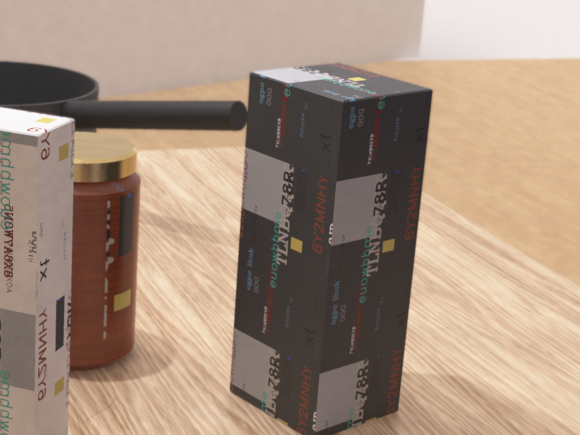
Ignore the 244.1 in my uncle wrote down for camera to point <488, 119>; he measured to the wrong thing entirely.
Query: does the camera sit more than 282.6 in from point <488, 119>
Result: No
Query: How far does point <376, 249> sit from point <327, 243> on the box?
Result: 1.4 in
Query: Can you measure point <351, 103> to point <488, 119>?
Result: 173.7 in
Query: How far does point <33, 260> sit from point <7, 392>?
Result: 3 in
